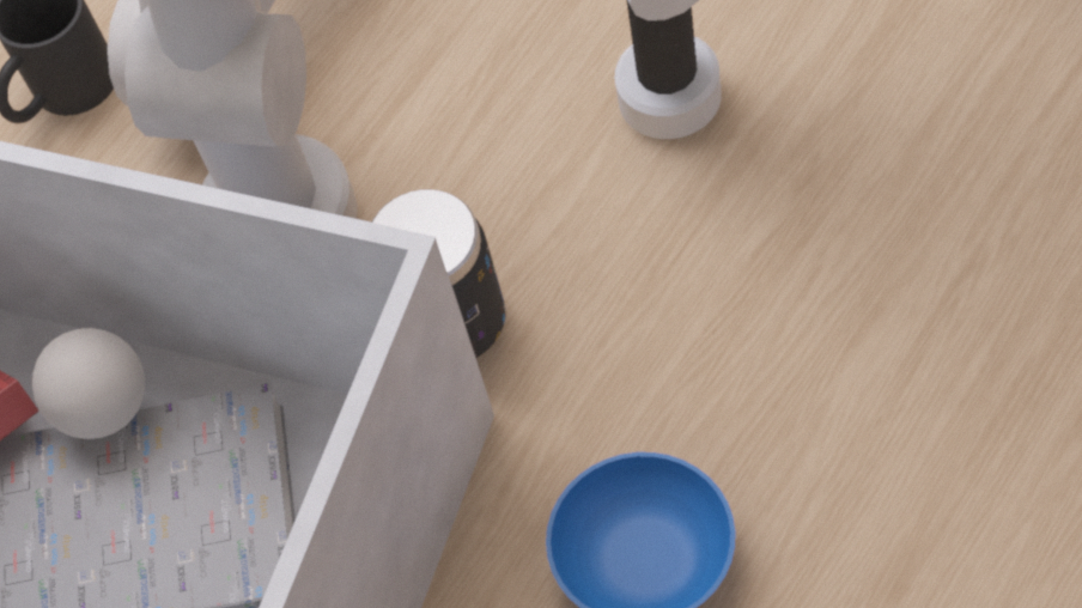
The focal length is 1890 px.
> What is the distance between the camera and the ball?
about 47.2 inches
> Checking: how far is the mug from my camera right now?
about 54.1 inches
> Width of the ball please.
about 2.7 inches
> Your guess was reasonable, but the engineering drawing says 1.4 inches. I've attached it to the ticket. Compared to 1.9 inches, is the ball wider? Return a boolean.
false
